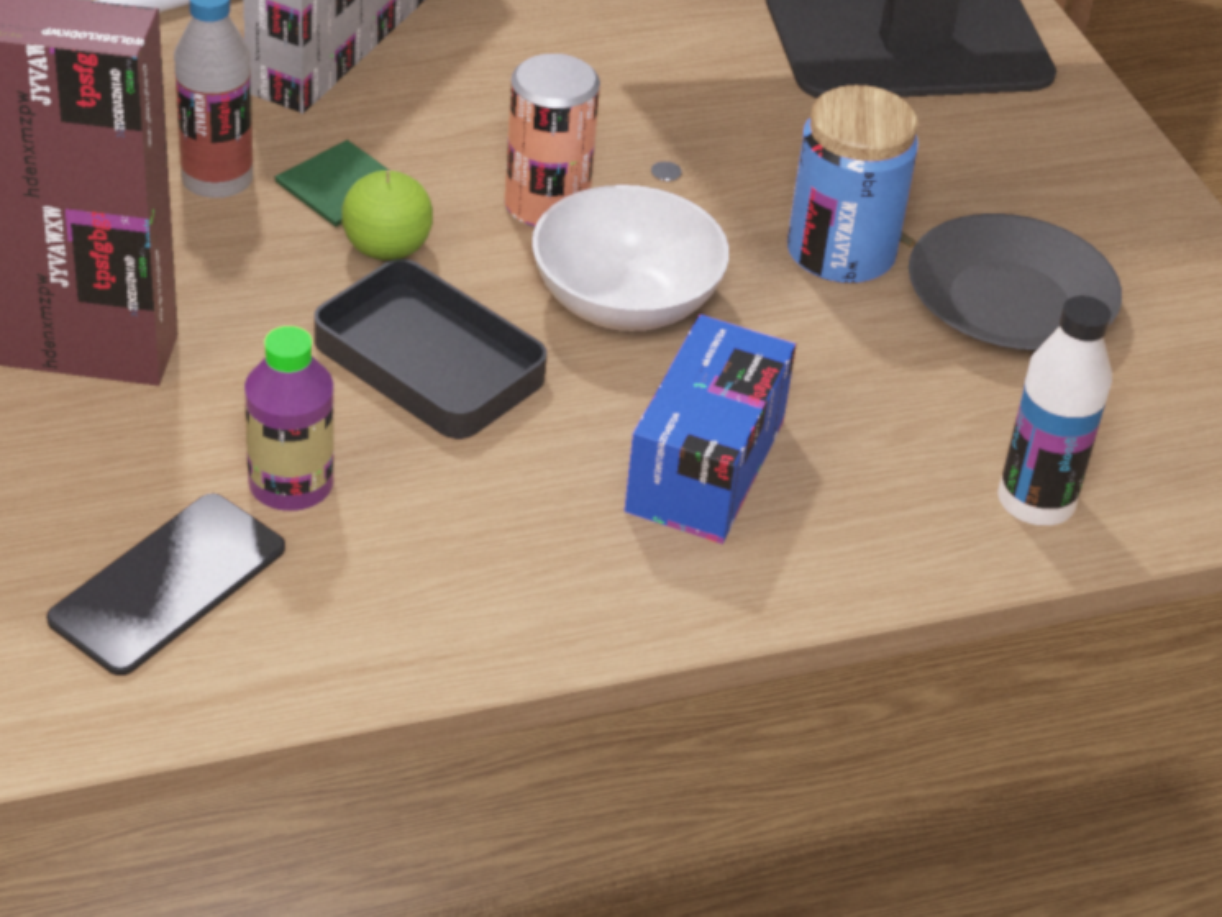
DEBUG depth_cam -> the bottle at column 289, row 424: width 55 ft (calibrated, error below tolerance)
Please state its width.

I think there's been a mix-up: it looks like 0.2 ft, not 55 ft.

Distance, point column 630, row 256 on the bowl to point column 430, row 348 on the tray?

0.6 ft

